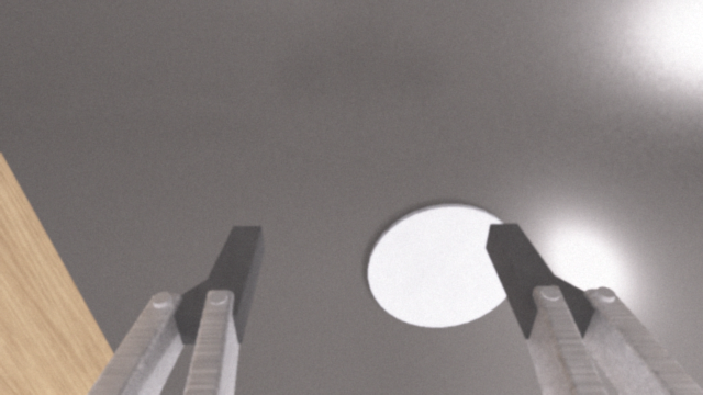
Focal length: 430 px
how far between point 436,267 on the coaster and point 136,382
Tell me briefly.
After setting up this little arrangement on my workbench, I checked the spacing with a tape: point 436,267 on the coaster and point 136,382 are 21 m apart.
That 21 m doesn't fit this picture. I'd estimate 21.1 cm.
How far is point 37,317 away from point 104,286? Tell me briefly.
Roughly 152 cm.
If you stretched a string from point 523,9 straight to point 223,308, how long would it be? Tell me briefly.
Straight line: 19.4 cm.
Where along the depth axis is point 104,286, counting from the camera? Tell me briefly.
Estimated at 29.2 cm.
